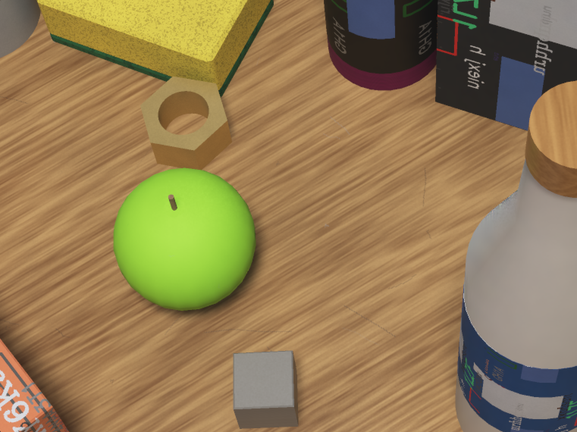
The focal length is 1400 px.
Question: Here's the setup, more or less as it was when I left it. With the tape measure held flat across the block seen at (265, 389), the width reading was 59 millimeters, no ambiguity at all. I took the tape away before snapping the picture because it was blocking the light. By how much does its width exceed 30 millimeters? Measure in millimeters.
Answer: 29

